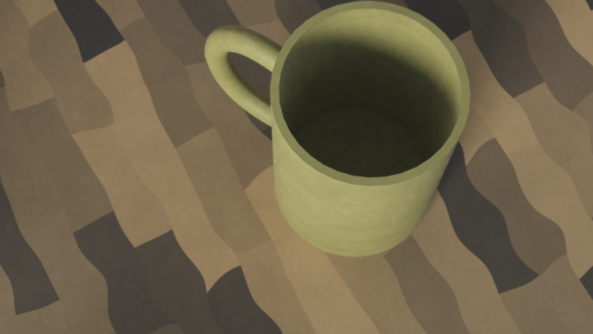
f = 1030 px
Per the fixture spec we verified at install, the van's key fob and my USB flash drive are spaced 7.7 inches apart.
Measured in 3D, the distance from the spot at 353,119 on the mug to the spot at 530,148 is 3.1 inches.
